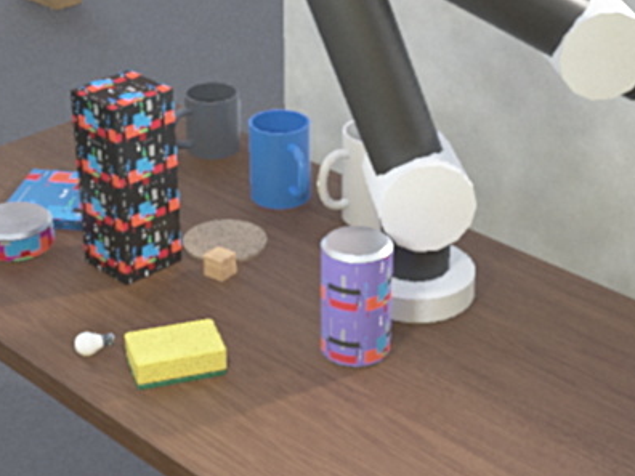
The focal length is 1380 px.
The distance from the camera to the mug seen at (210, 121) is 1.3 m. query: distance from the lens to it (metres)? 1.3
